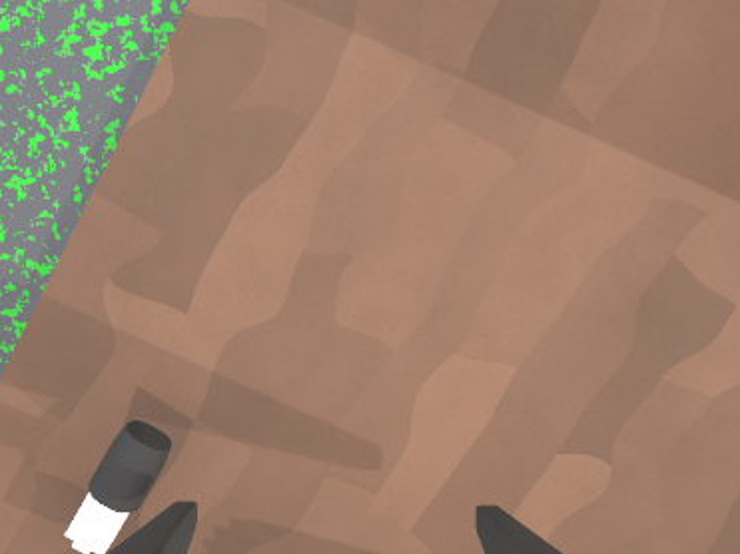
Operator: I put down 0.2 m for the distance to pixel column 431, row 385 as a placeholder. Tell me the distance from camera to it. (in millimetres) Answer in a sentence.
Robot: The camera is separated from pixel column 431, row 385 by 155 mm.
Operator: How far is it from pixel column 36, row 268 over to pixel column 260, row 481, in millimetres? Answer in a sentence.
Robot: From pixel column 36, row 268 to pixel column 260, row 481 it is 85 mm.
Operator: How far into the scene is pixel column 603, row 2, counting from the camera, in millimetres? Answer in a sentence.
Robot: Relative to the camera, pixel column 603, row 2 sits at a depth of 144 mm.
